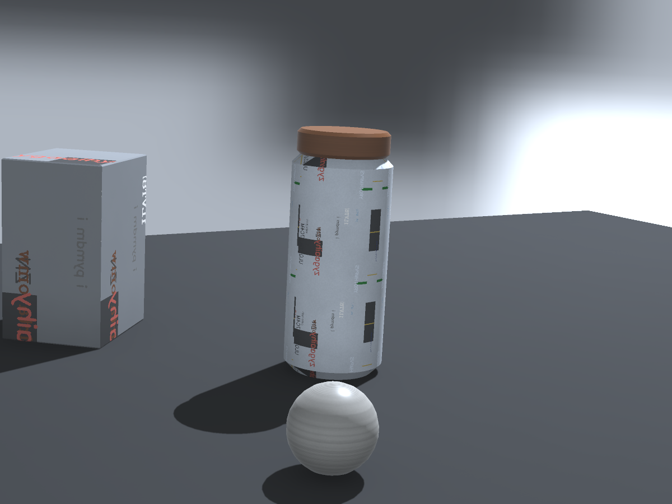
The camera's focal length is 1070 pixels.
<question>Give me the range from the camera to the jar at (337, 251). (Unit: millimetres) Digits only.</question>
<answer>618</answer>
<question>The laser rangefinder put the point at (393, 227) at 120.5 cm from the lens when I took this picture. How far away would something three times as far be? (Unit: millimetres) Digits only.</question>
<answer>3615</answer>
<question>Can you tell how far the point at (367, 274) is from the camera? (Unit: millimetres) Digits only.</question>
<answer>626</answer>
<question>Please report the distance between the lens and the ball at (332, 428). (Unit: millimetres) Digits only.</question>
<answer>473</answer>
